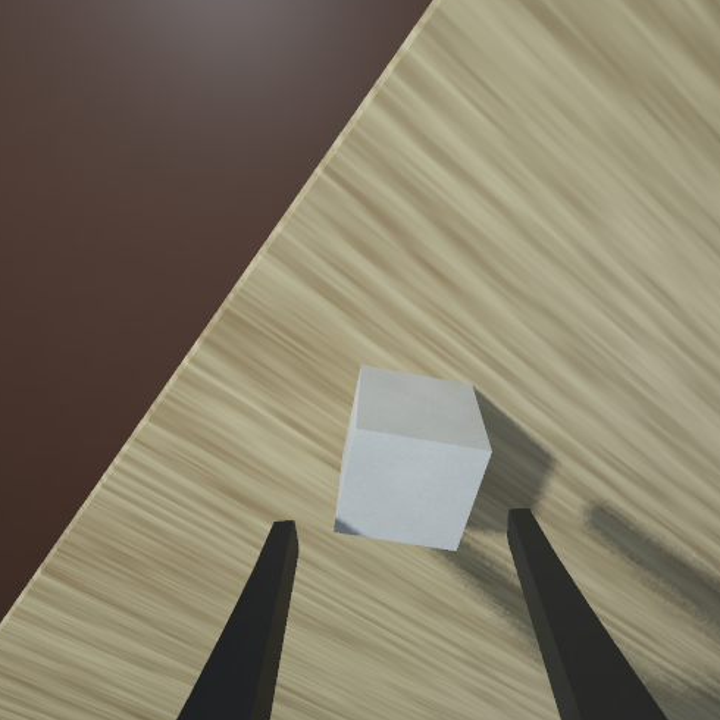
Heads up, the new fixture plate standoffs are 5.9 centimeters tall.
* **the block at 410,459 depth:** 15.9 centimeters
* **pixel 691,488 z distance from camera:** 21 centimeters
